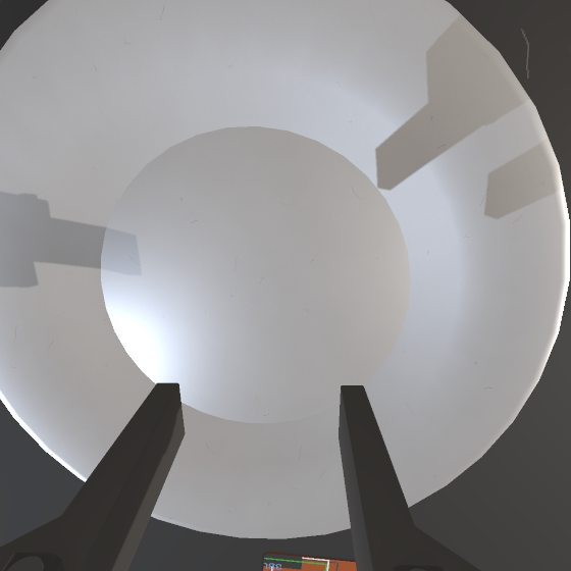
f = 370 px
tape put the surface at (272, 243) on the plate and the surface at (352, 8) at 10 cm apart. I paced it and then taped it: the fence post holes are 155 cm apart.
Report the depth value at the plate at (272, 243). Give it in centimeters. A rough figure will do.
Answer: Roughly 19 cm
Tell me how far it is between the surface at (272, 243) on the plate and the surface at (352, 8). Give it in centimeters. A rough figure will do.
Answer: 10 cm
